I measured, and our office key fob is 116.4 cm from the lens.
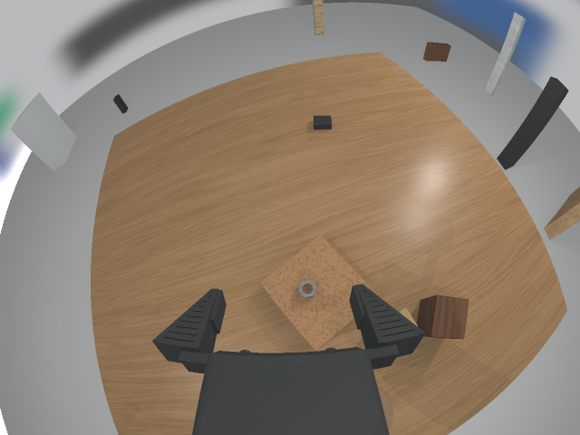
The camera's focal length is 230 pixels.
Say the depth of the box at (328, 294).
around 22.1 cm

